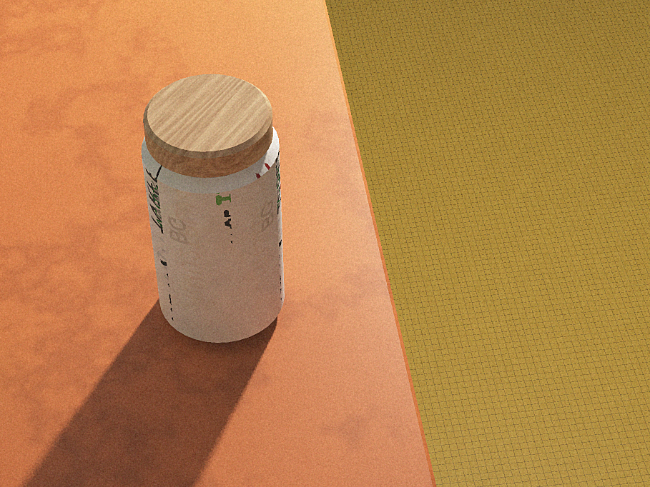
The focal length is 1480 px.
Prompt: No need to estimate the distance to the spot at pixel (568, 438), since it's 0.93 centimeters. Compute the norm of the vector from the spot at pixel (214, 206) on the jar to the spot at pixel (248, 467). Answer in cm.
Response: 11.8 centimeters

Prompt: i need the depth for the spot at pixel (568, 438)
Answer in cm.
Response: 0.93 centimeters can't be right. It looks like about 166.3 centimeters.

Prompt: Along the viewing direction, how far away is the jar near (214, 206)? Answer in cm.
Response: 63.8 centimeters

